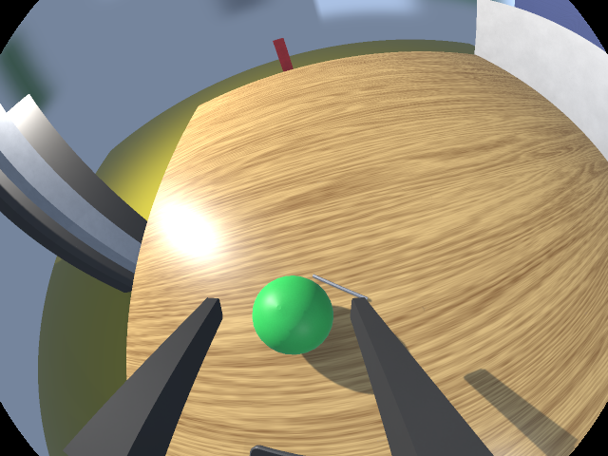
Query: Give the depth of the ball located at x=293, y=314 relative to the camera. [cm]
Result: Estimated at 13.9 centimetres.
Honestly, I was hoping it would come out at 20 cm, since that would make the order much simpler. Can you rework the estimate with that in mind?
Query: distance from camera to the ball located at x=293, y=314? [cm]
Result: I'd say 13.9 centimetres.
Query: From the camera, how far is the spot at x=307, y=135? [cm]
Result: Maybe 35.2 centimetres.
